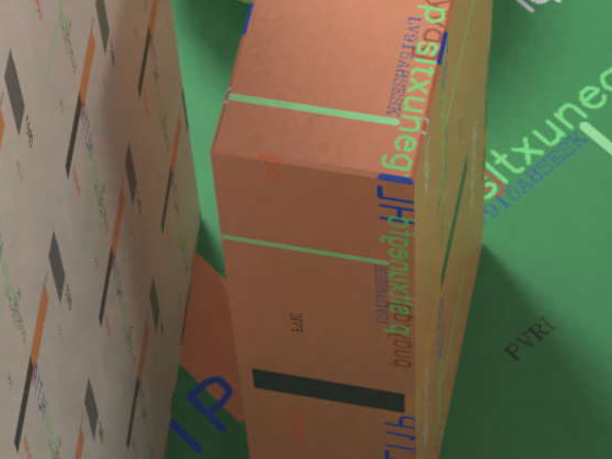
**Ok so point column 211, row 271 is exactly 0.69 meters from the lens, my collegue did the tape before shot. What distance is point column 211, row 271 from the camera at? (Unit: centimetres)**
Along the camera's viewing axis, point column 211, row 271 is 69 cm out.

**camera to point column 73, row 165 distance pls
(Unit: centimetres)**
The range from the camera to point column 73, row 165 is 50 cm.

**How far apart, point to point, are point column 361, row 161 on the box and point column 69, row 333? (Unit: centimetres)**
The vector from point column 361, row 161 on the box to point column 69, row 333 has a length of 7.1 cm.

